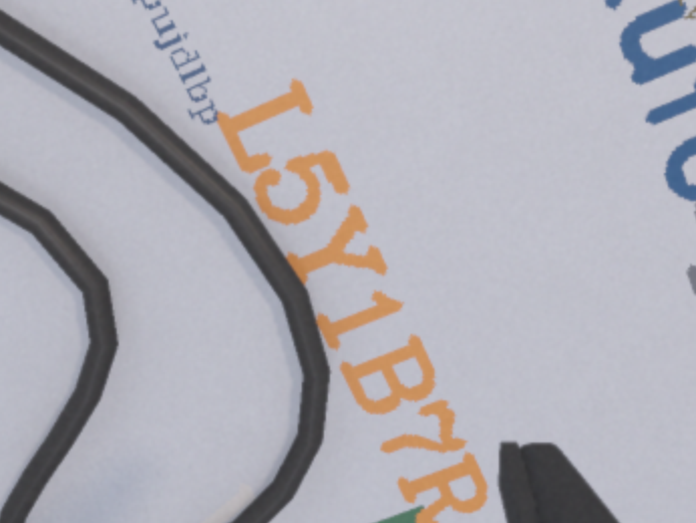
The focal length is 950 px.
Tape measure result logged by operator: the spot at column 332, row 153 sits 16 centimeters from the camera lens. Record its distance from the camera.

16 centimeters

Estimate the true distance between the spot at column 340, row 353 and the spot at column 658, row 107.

6.9 centimeters

